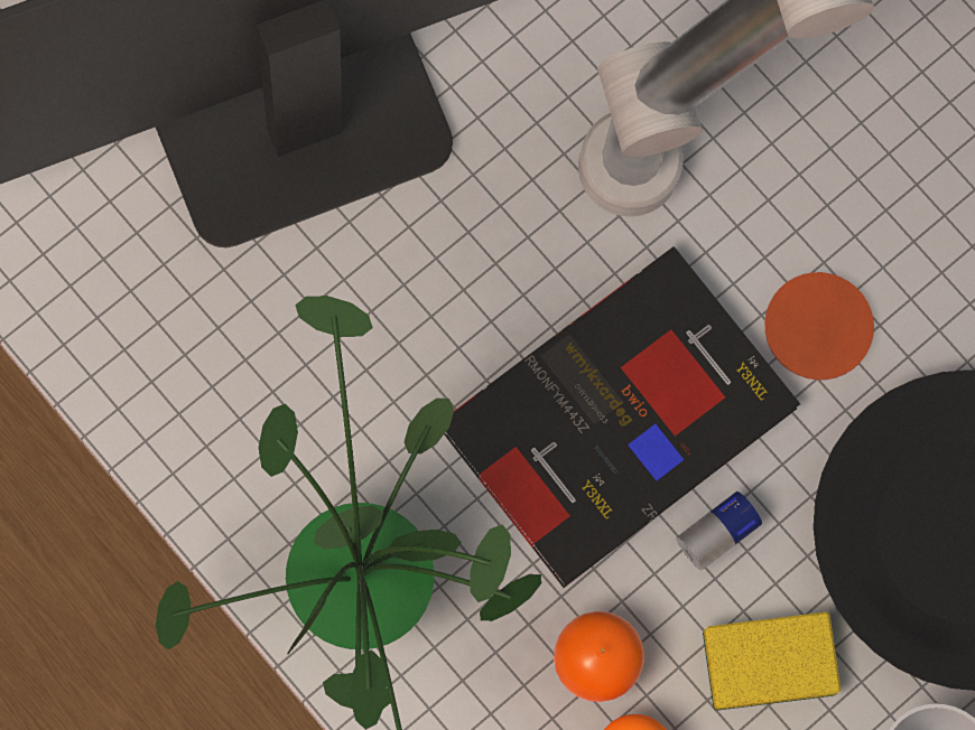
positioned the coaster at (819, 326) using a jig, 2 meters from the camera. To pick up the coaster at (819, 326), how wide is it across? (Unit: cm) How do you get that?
Depth = 200.0 cm (your figure)
Edge pixels: (764, 325), (873, 325)
Size in pixels = 873 - 764 = 109 px
Focal length ≈ 3160 px
True size = depth × size in pixels / focal length = 200.0 × 109 / 3160 = 6.9 cm
